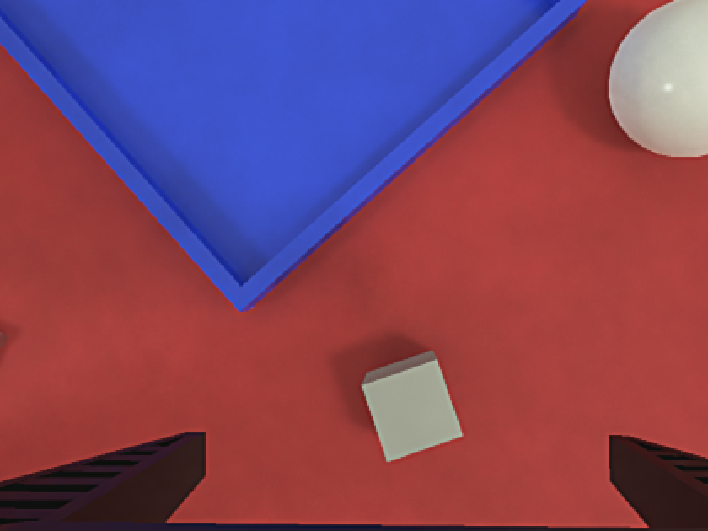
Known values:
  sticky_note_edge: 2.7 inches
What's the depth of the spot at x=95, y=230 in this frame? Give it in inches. Depth: 10.8 inches.
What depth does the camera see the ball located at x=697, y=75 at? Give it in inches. I'd say 7.6 inches.
